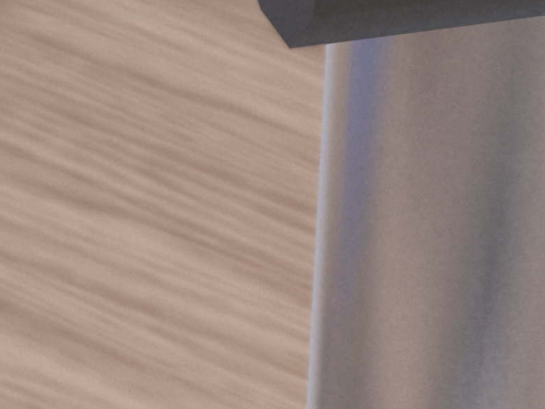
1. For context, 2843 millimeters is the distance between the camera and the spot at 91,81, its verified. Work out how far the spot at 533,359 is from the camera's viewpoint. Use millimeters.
That's 539 millimeters.
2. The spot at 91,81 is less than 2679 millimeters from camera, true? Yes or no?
no
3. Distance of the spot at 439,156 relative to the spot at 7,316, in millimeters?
It comes to 2132 millimeters.
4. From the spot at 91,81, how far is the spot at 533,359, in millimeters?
Straight line: 2317 millimeters.
